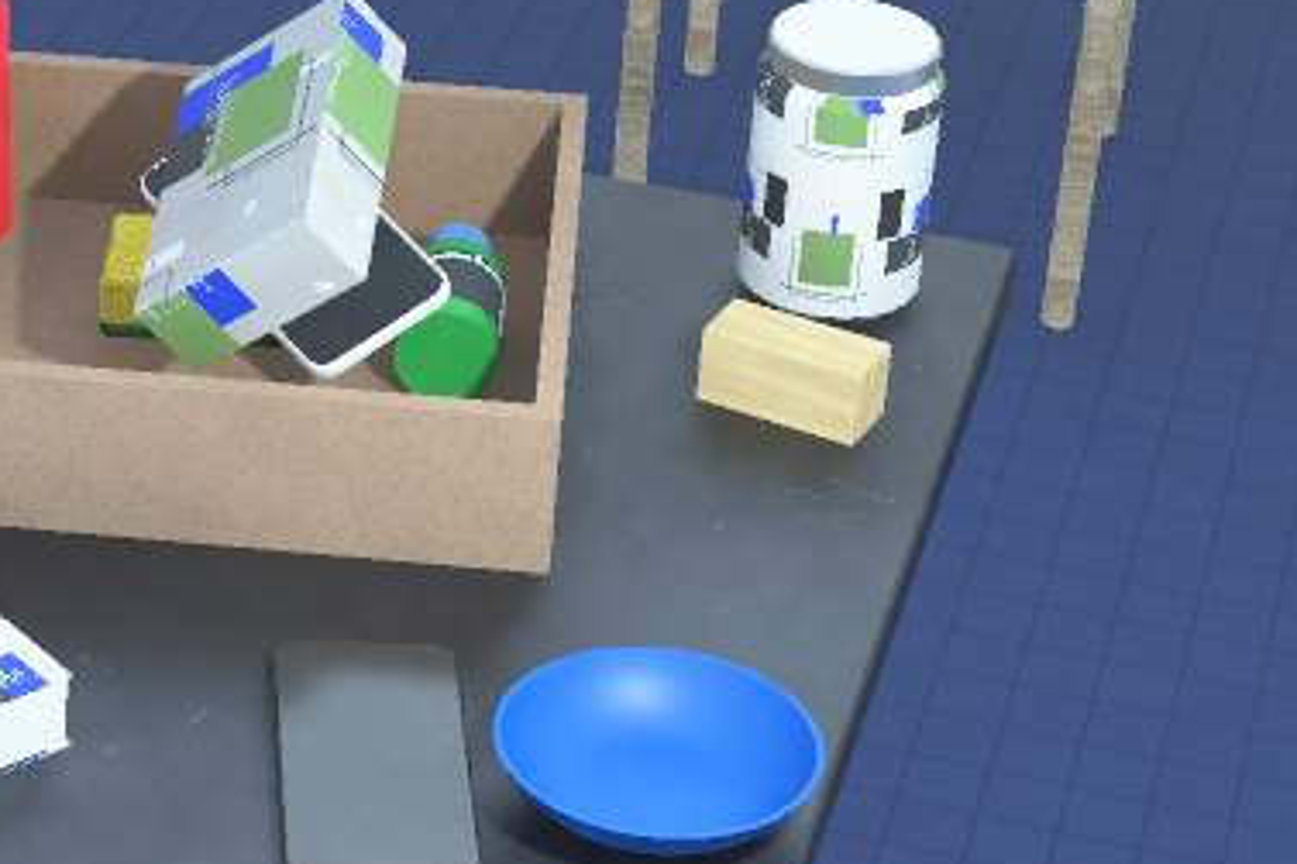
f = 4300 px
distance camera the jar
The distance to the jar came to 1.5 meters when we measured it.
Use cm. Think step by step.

Distance from the camera = 150.0 cm, as given
Answer: 150.0 cm
